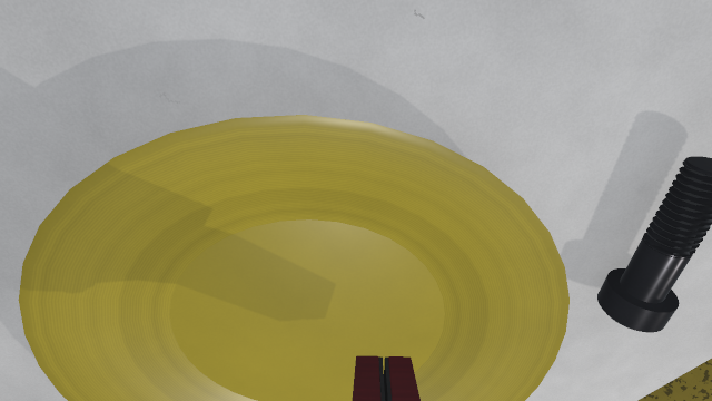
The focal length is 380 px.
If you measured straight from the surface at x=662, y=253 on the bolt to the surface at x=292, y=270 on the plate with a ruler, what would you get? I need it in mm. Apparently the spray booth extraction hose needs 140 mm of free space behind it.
137

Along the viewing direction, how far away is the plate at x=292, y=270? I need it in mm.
151

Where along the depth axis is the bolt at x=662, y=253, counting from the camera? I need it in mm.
138

